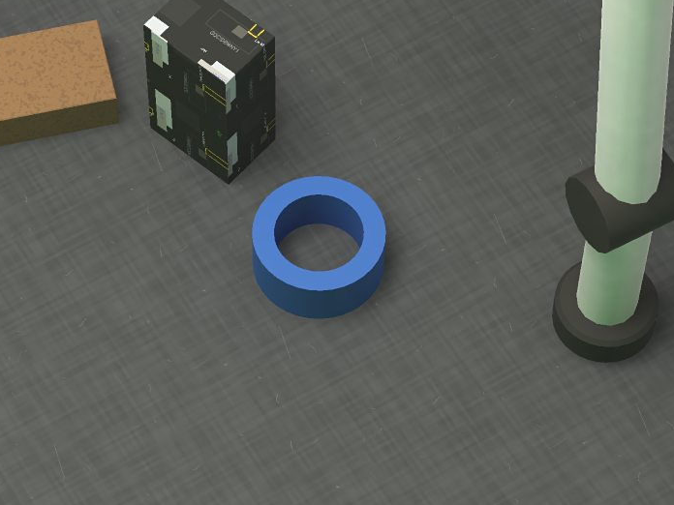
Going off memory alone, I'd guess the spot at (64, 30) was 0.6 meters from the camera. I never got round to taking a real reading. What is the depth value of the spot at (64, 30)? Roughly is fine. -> 2.6 meters
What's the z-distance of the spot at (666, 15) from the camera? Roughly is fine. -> 2.2 meters
